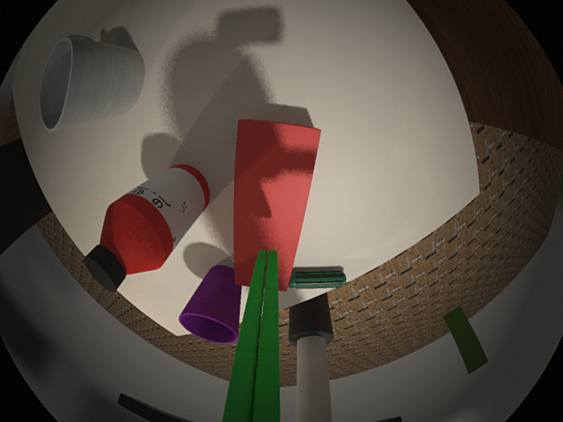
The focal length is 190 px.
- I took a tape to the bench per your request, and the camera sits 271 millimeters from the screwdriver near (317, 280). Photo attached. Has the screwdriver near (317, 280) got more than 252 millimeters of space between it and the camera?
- yes
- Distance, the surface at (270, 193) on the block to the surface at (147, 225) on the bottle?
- Straight line: 112 millimeters.
